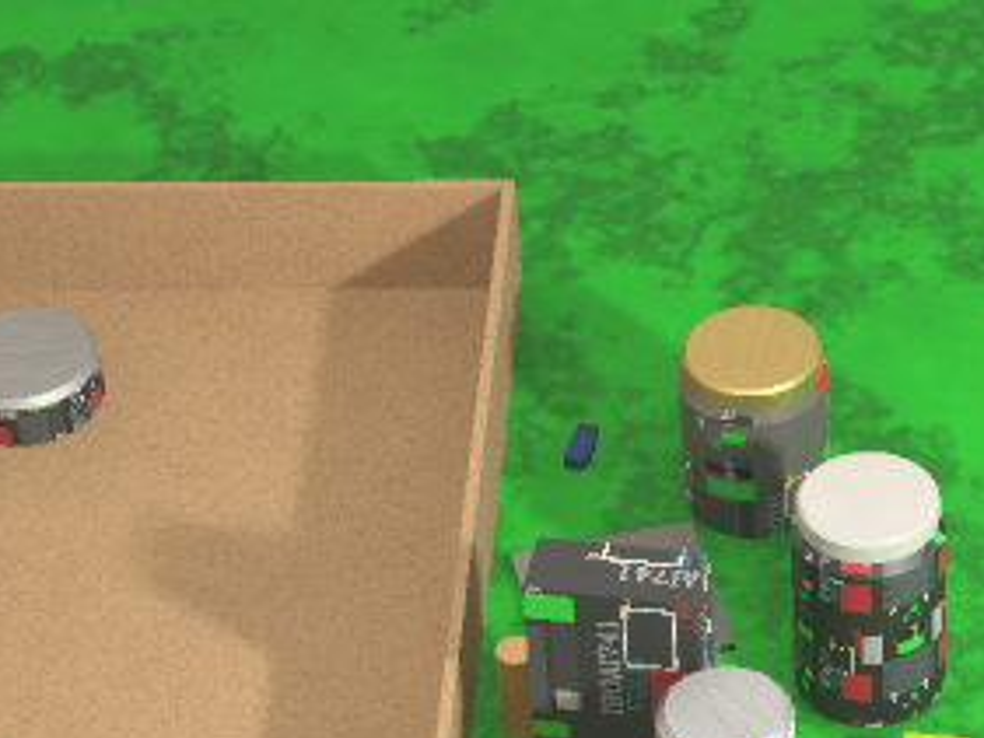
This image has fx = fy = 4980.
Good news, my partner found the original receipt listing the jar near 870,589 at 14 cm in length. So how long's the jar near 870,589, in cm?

14 cm

